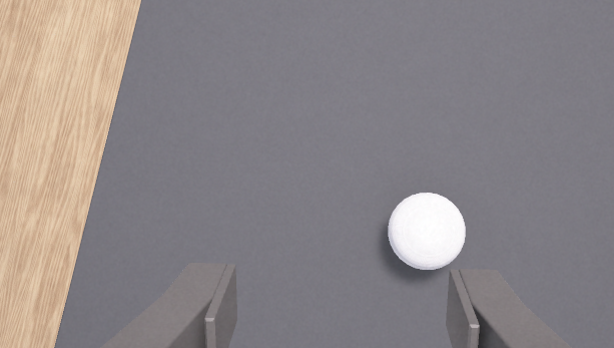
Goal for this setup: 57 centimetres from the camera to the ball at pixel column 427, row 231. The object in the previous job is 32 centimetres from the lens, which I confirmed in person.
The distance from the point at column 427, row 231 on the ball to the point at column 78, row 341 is 29 centimetres.
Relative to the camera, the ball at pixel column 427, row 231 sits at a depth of 43 centimetres.
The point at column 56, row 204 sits 139 centimetres from the camera.
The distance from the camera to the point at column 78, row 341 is 51 centimetres.
